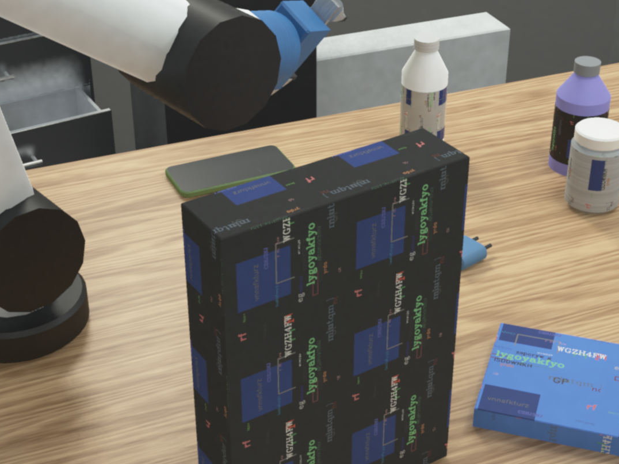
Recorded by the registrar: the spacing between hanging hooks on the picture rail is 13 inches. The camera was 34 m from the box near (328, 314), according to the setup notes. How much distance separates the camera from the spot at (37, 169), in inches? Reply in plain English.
The depth is 56.6 inches.

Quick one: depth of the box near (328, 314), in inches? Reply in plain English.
It looks closer to 33.5 inches, so I'd double-check that 34 m.

